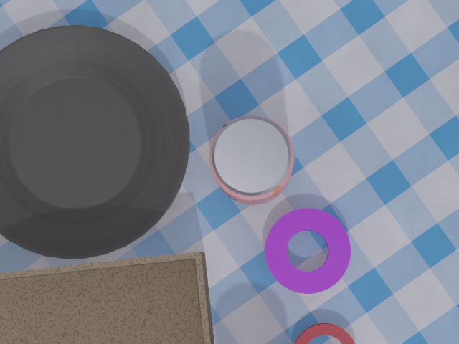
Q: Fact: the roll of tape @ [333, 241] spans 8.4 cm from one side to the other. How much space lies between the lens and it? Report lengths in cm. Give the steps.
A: Real span = 8.4 cm (your figure)
Edge pixels: (265, 250), (350, 250)
Span in pixels = 350 − 265 = 85 px
Focal length ≈ 1660 px
Distance from the camera = focal length × real span ÷ span in pixels = 1660 × 8.4 ÷ 85 = 164.0 cm
